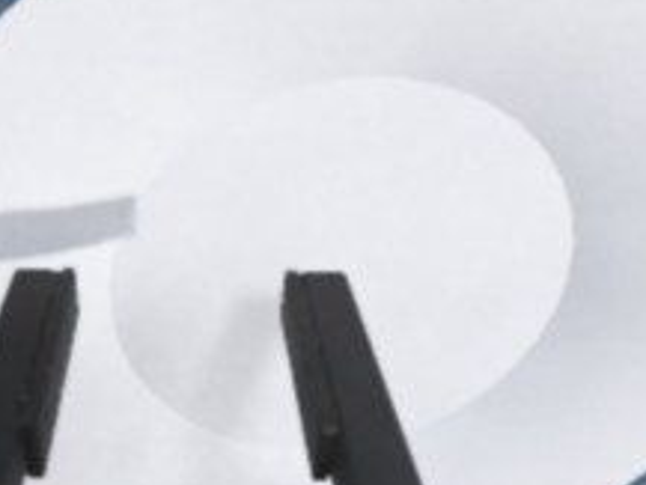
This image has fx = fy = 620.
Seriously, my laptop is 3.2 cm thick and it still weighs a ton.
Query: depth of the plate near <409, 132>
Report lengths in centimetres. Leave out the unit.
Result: 11
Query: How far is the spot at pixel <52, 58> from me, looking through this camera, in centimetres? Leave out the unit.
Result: 7.9
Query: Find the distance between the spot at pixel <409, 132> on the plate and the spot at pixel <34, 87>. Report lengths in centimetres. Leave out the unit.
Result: 6.2
